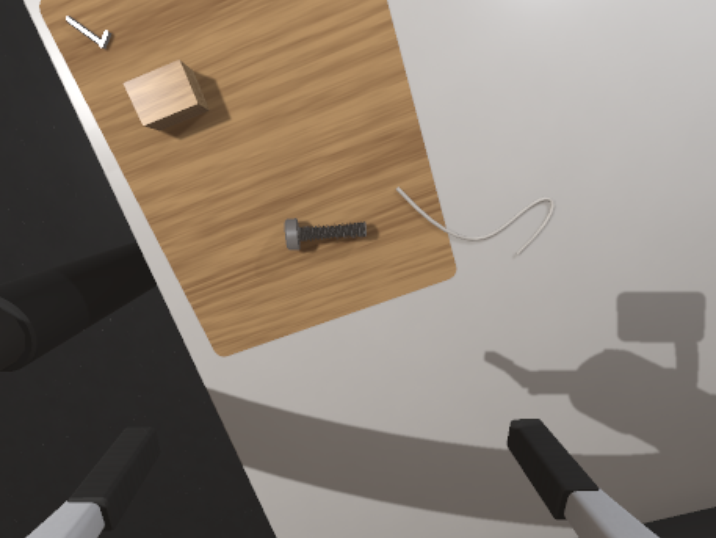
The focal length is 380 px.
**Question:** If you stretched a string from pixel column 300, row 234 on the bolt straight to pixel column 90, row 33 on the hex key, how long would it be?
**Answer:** ~0.243m

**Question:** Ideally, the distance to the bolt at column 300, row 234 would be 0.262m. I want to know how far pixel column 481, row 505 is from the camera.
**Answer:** ~0.485m

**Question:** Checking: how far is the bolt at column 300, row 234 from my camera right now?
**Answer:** ~0.37m

